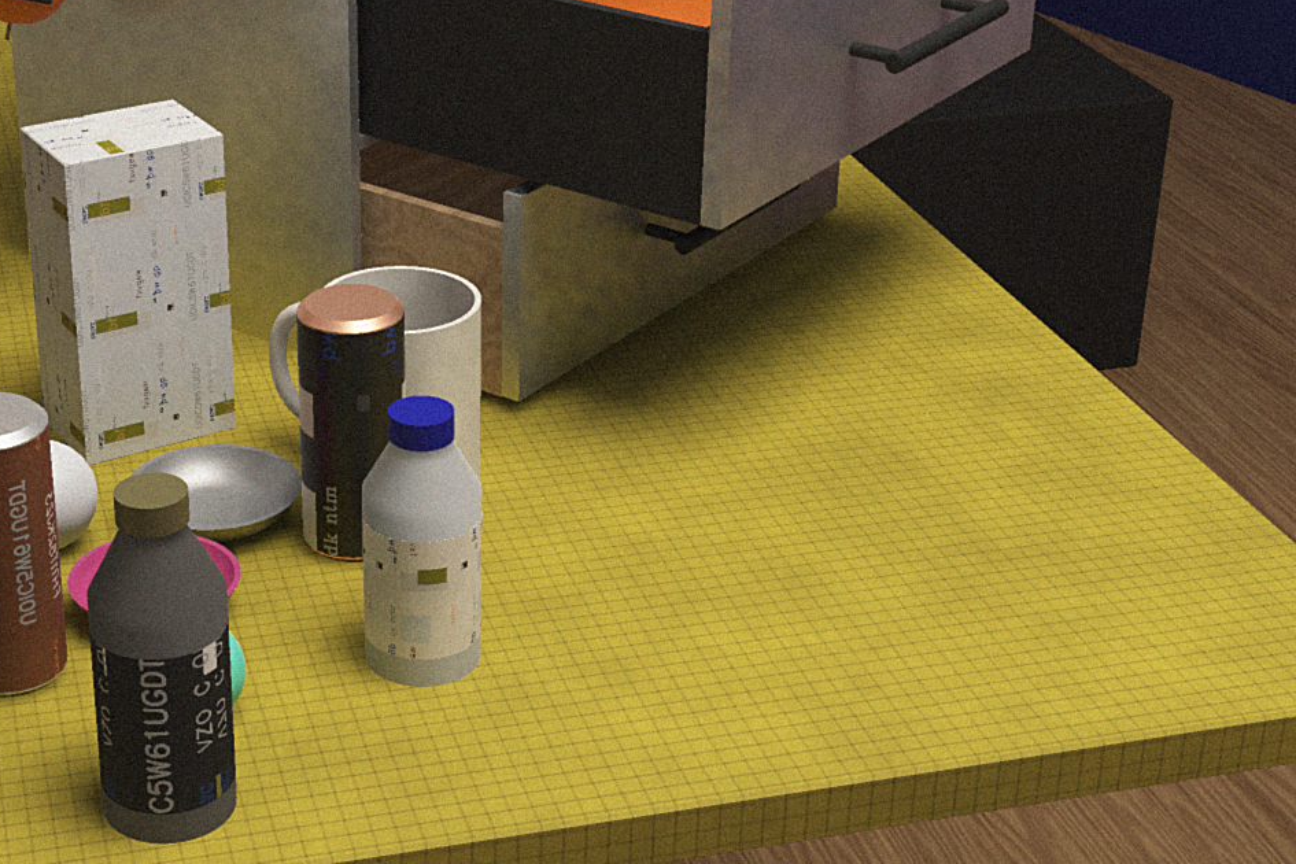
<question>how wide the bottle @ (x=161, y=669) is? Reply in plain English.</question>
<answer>It measures about 55mm.</answer>
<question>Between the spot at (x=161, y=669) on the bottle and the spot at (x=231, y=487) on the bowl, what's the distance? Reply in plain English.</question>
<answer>About 308mm, straight-line.</answer>
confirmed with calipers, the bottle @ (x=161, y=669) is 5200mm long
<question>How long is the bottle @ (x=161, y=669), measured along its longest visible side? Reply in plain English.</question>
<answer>I think there's been a mix-up: it looks like 158mm, not 5200mm.</answer>
